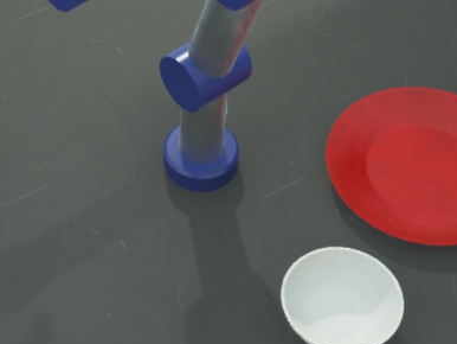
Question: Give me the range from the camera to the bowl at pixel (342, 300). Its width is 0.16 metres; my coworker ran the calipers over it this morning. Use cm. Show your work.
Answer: Actual size ≈ 16.0 cm (as stated)
Opposite edges: (300, 259), (383, 342)
Size in pixels = √((383 − 300)² + (342 − 259)²) = 117 px
Focal length ≈ 1080 px
Distance = focal length × actual size ÷ size in pixels = 1080 × 16.0 ÷ 117 = 147.7 cm
